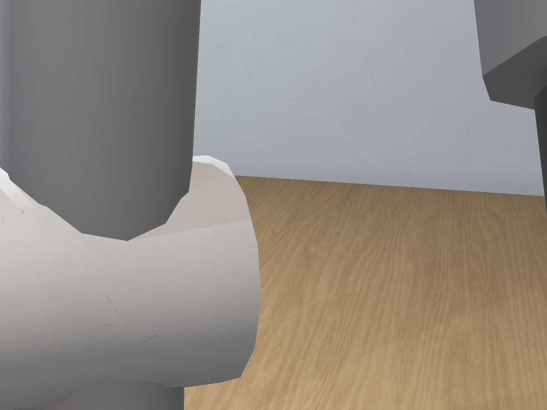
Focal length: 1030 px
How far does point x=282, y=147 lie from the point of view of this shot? 1623 mm
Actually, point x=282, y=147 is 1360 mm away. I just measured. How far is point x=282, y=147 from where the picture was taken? 1360 mm
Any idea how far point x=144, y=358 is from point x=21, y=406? 46 mm
